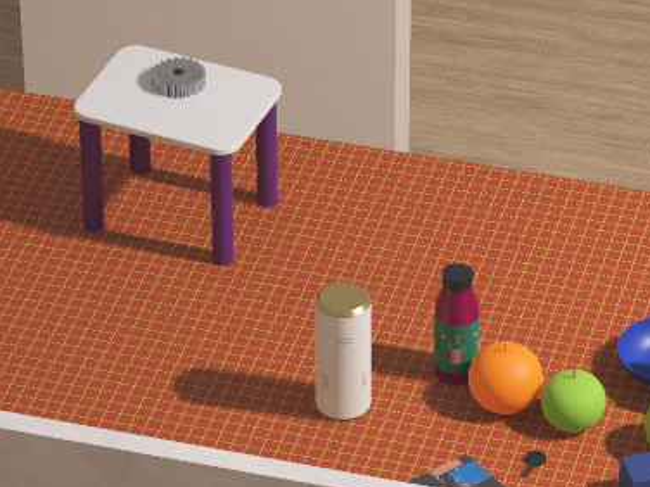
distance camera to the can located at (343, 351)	3.99 m
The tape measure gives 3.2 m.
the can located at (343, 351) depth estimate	3.2 m
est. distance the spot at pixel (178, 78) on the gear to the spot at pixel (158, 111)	0.04 m
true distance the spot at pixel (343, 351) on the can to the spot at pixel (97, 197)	0.32 m
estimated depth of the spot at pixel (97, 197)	3.42 m
